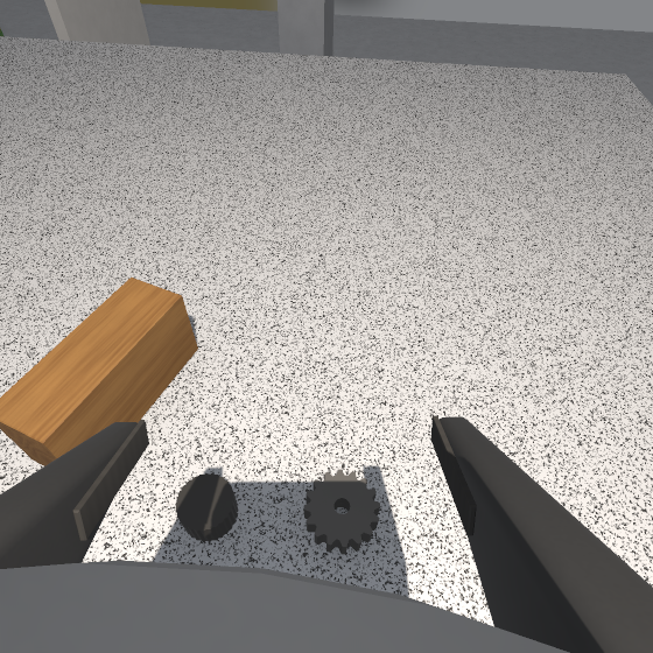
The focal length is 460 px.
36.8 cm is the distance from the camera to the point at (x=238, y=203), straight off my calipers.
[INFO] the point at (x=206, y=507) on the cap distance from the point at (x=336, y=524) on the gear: 5.6 cm.
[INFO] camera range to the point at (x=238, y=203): 36.8 cm.
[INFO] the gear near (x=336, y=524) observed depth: 19.4 cm.
